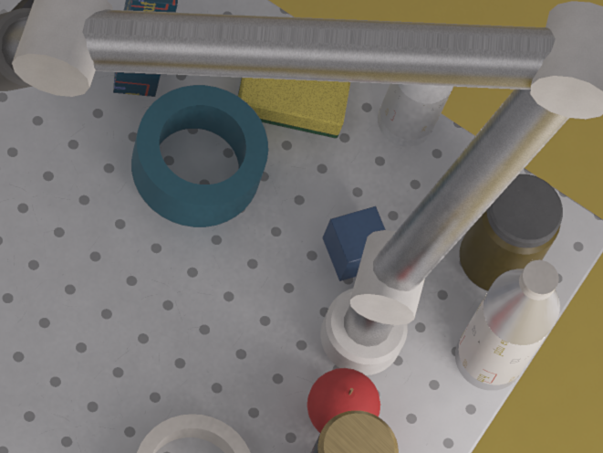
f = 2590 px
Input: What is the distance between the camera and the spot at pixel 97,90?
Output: around 2.3 m
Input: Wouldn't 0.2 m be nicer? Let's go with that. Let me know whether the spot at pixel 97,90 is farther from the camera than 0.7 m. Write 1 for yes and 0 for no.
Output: 1
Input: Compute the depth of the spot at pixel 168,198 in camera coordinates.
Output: around 2.2 m
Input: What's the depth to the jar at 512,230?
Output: around 2.2 m
